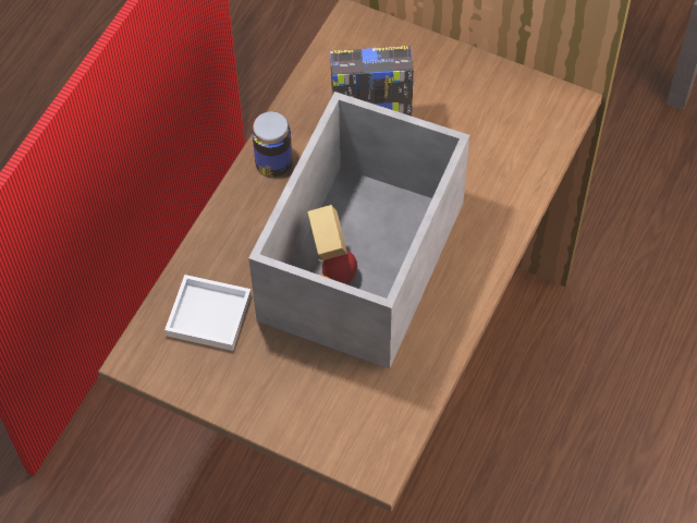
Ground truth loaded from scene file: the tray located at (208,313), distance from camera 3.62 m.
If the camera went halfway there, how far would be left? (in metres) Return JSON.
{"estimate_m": 1.81}

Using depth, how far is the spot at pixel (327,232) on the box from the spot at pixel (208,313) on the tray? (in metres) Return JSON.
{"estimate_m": 0.35}

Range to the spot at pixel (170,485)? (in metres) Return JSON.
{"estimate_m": 4.44}

